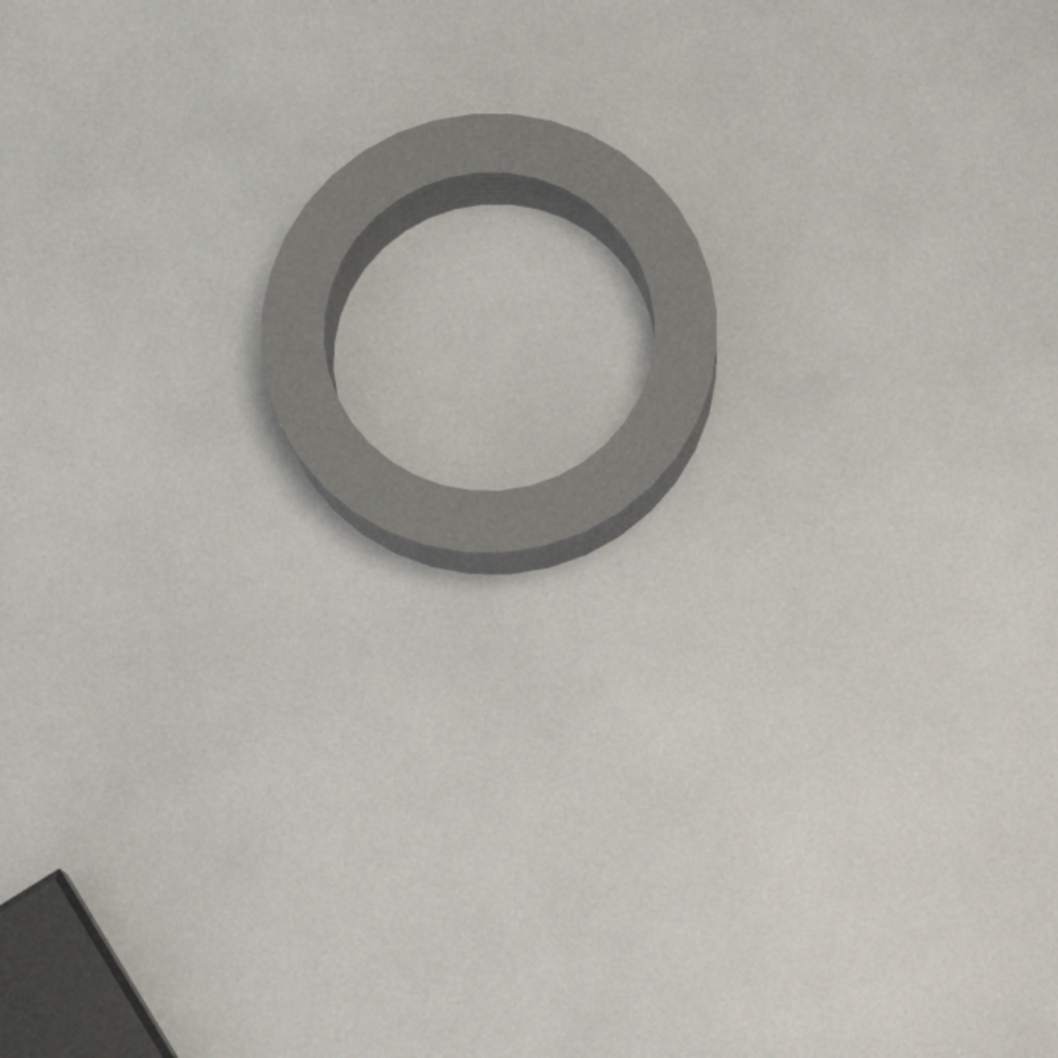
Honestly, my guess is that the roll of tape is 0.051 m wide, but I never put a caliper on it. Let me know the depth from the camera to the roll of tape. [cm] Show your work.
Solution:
Physical span ≈ 10.4 cm
Edges: (261, 343), (716, 343)
Span in pixels = 716 - 261 = 455 px
Focal length ≈ 3620 px
Depth = focal length × physical span / span in pixels = 3620 × 10.4 / 455 = 82.7 cm
